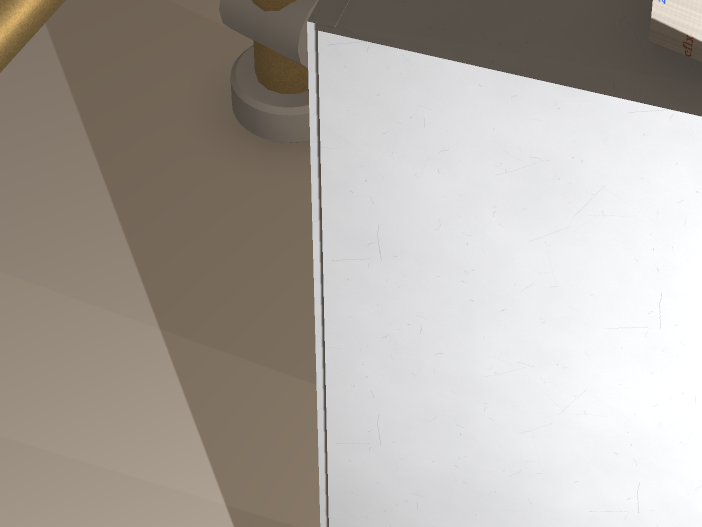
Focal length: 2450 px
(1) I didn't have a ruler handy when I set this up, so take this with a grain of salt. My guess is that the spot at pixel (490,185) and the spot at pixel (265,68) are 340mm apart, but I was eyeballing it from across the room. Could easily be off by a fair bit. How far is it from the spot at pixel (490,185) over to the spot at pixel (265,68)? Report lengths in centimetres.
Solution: 75 centimetres
